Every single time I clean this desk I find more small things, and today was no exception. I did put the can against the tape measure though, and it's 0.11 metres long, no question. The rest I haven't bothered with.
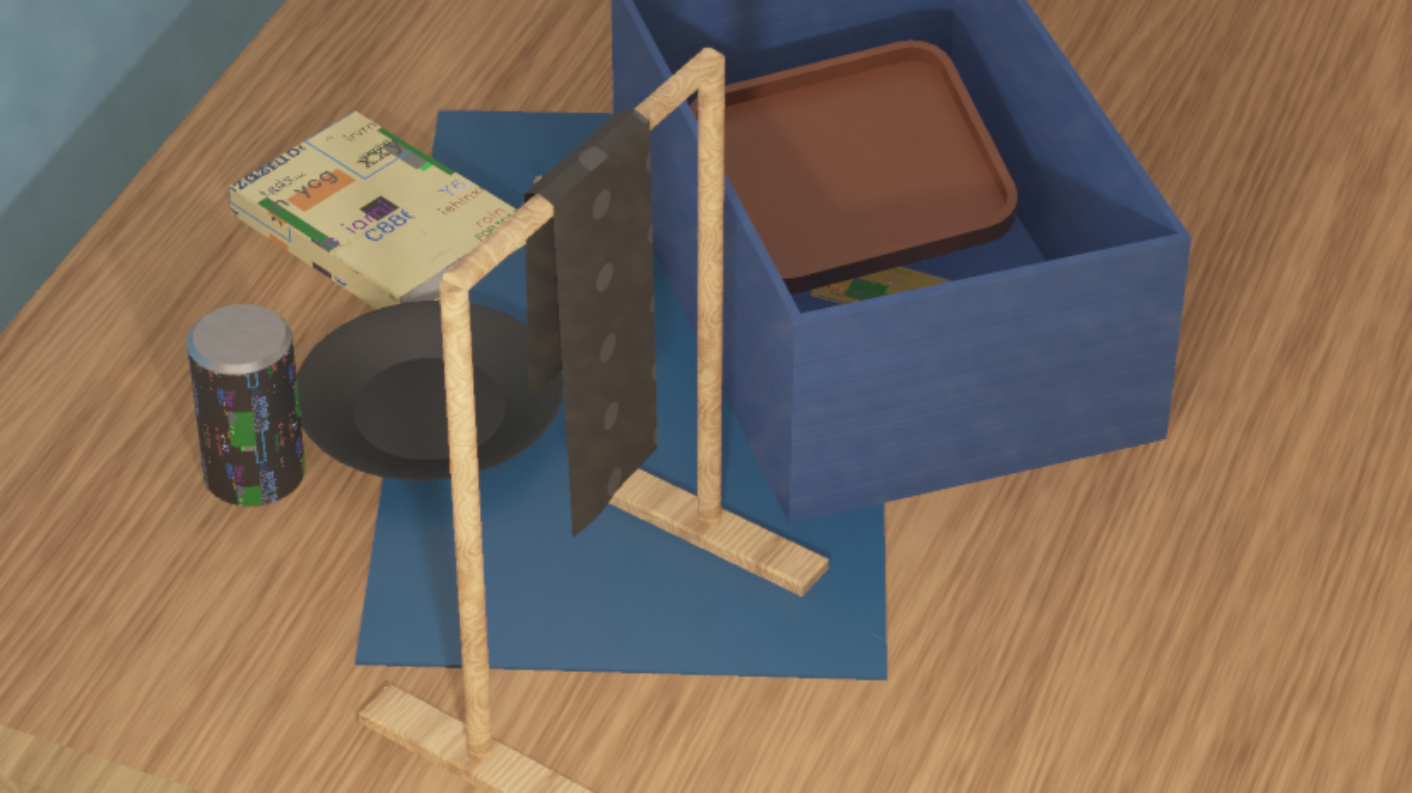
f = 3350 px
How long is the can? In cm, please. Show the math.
Physical size = 11.0 cm (from the question)
So the length is 11.0 cm.
